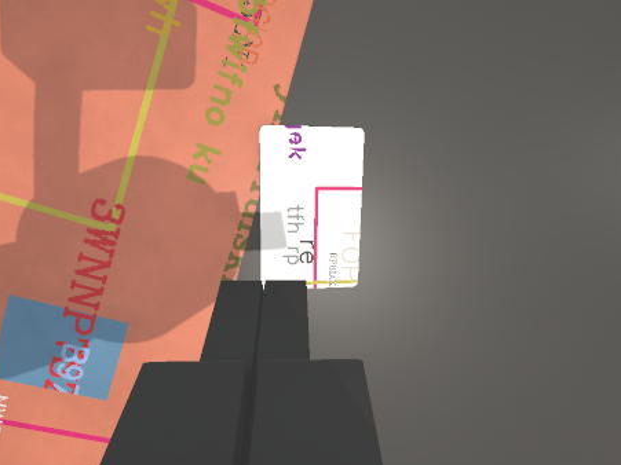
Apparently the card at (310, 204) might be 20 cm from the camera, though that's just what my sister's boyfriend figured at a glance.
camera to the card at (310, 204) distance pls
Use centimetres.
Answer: 17.5 centimetres
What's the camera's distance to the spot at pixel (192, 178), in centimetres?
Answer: 16.3 centimetres
